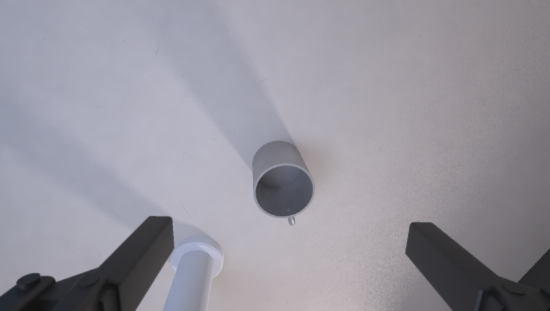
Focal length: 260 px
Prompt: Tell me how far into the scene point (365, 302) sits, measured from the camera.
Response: 0.566 metres.

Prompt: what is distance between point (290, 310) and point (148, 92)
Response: 0.499 metres.

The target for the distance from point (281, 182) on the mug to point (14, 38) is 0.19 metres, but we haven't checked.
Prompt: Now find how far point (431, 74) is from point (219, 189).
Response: 0.375 metres.

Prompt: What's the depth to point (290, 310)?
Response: 0.553 metres.

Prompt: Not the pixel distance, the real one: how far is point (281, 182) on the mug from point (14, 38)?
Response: 0.403 metres.

